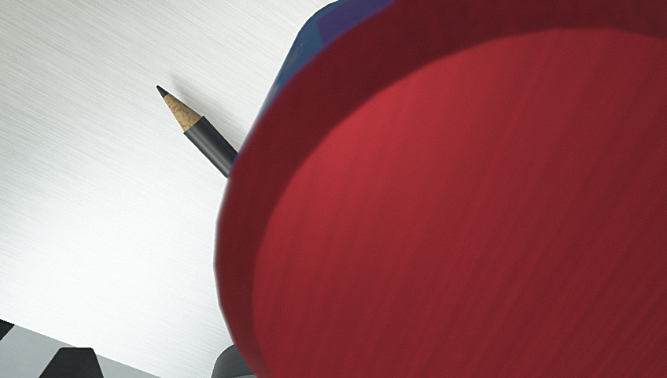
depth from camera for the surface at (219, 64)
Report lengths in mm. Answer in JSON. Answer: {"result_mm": 152}
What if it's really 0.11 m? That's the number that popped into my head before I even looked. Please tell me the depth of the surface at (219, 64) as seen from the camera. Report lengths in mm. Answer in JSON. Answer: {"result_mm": 152}
